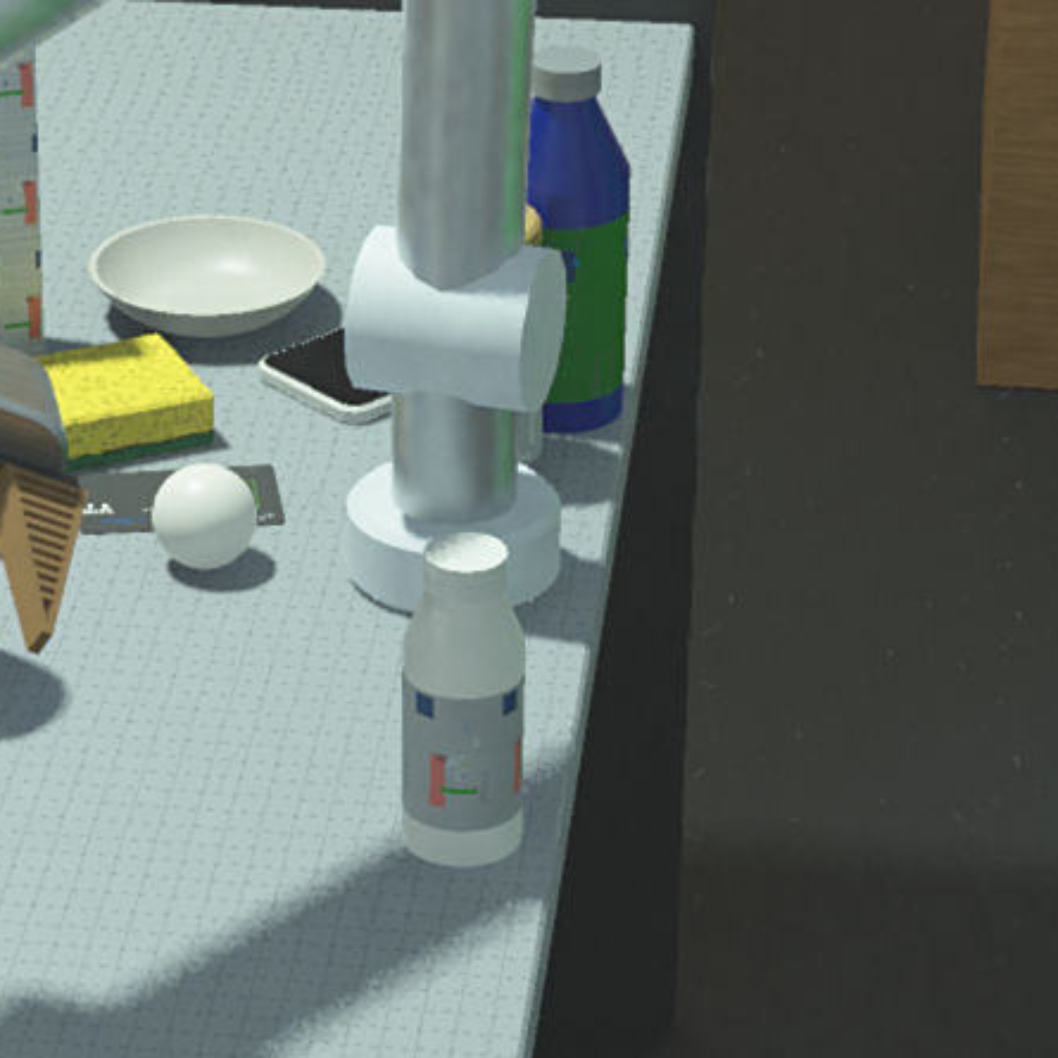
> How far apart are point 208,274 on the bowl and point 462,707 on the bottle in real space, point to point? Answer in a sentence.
The direct distance between point 208,274 on the bowl and point 462,707 on the bottle works out to 0.52m.
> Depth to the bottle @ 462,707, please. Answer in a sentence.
Relative to the camera, the bottle @ 462,707 sits at a depth of 1.74m.
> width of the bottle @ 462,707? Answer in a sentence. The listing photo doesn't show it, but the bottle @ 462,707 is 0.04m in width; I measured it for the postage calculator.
The true width of the bottle @ 462,707 is 0.04m.
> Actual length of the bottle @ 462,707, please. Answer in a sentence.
The span of the bottle @ 462,707 along its longest direction is 0.11m.
